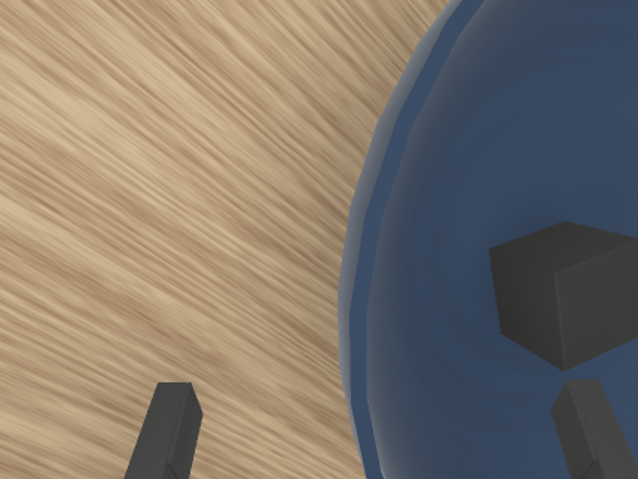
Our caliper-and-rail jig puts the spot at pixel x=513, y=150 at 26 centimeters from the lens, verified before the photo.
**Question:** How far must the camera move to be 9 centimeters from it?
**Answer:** 17 centimeters.

